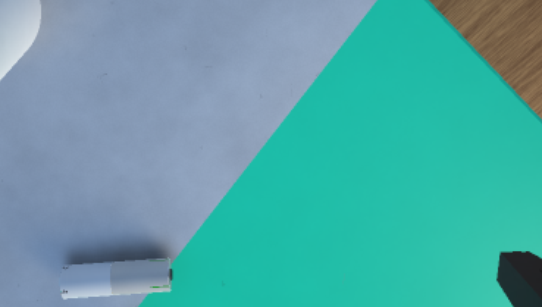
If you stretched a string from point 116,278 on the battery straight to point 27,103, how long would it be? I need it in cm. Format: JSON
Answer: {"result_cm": 12.5}
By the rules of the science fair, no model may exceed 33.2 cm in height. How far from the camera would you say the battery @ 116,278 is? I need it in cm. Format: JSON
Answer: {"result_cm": 43.2}
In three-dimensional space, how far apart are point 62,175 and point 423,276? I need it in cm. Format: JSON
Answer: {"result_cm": 25.1}
